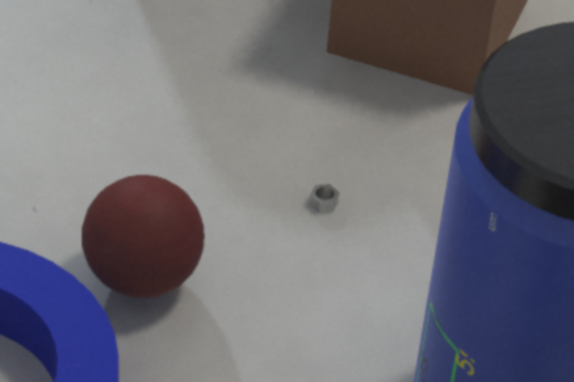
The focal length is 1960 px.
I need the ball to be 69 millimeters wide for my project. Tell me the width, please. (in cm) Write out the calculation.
Distance ≈ 67.0 cm
Endpoints: (82, 236), (204, 236)
Apparent span = 204 − 82 = 122 px
True span = distance × apparent span ÷ focal length = 67.0 × 122 ÷ 1960 = 4.2 cm
